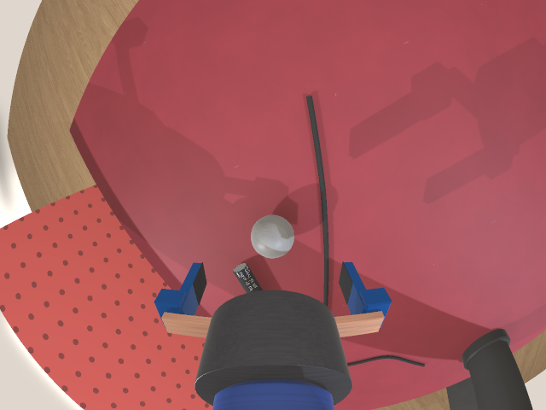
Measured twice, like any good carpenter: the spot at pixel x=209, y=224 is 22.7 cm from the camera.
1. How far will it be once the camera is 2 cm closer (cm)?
20.7 cm
